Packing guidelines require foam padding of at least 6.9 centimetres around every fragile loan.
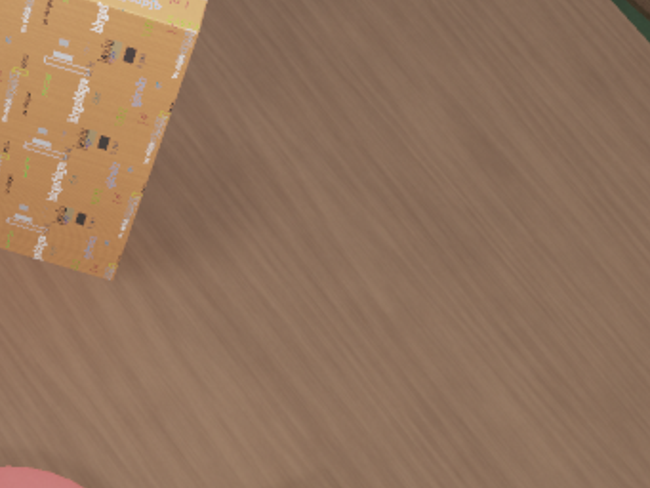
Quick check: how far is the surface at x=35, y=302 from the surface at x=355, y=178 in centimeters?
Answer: around 27.2 centimeters
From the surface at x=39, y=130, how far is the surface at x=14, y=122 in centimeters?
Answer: around 1.6 centimeters
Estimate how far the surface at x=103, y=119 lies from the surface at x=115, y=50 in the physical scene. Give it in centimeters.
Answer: around 6.9 centimeters
